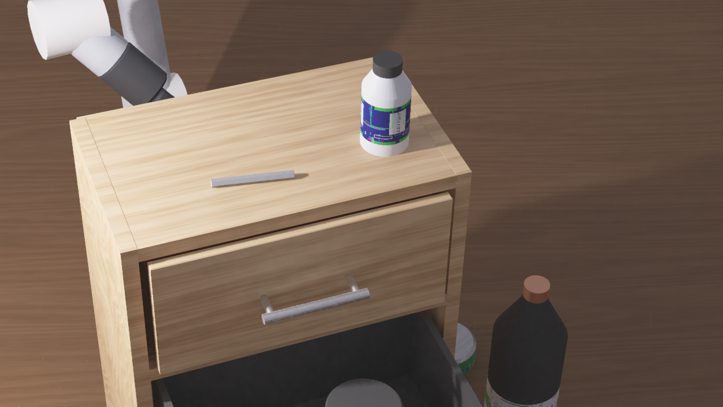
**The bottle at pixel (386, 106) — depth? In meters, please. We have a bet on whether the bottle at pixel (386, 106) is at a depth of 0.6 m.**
Approx. 1.5 m.

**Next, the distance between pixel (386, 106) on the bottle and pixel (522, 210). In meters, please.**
Approx. 0.8 m.

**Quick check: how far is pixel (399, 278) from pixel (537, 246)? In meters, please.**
Approx. 0.7 m.

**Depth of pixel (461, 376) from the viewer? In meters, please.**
Approx. 1.6 m.

